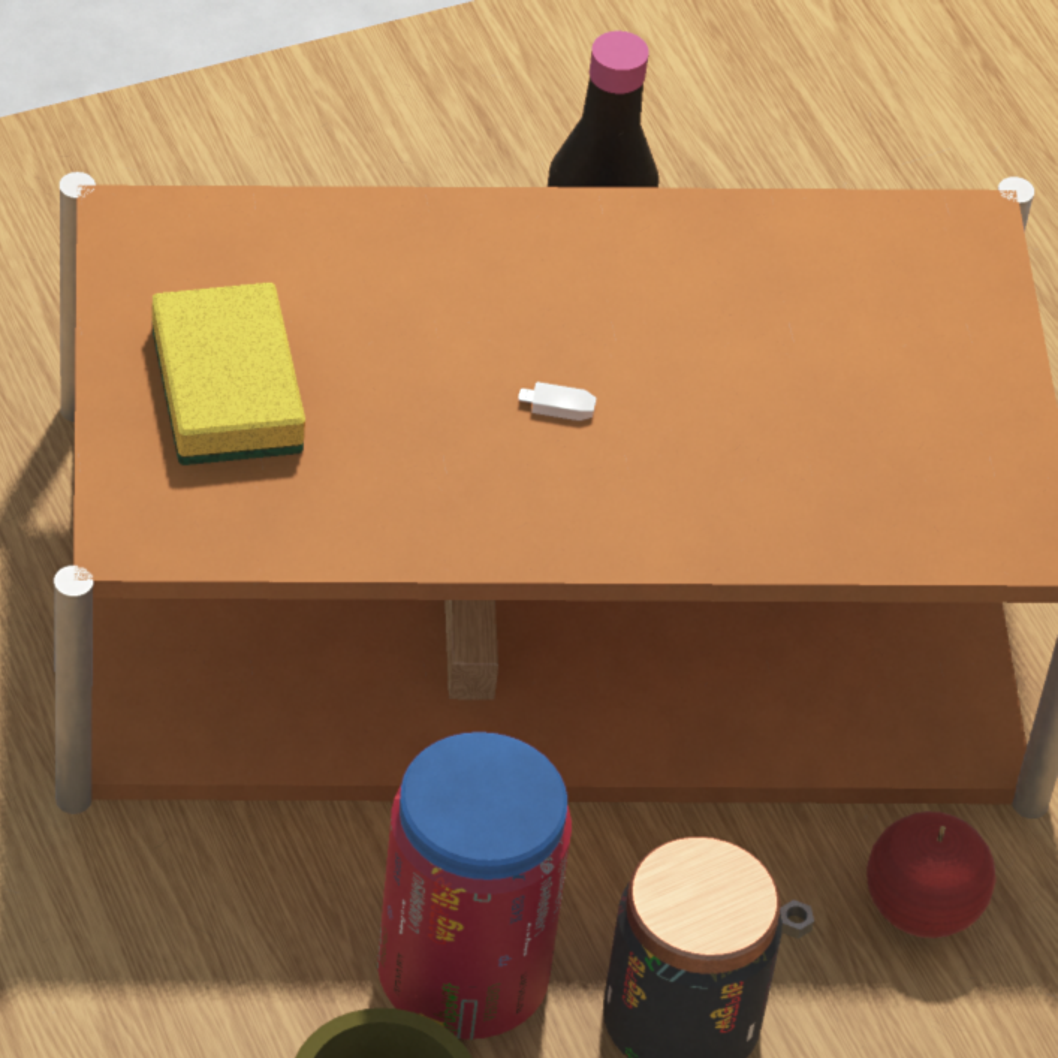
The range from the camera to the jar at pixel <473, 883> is 6.7 ft.
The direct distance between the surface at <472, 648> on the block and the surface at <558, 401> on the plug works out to 0.5 ft.
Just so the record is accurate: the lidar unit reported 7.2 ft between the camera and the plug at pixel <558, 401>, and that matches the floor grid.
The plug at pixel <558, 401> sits 7.2 ft from the camera.
